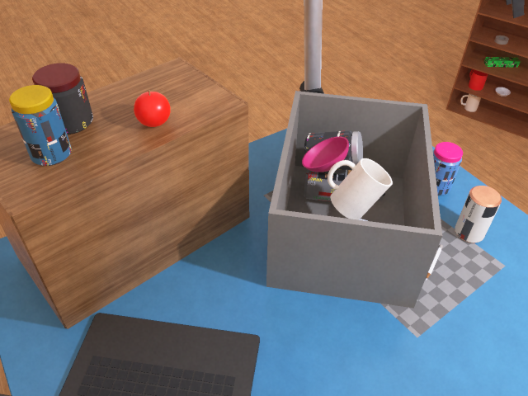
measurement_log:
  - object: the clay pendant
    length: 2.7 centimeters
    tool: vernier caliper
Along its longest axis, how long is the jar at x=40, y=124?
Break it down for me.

Distance ≈ 80.2 cm
Opposite edges: (27, 85), (53, 164)
Span in the image = √((53 − 27)² + (164 − 85)²) = 83 px
Focal length ≈ 510 px
Real span = distance × span in the image ÷ focal length = 80.2 × 83 ÷ 510 = 13.1 cm
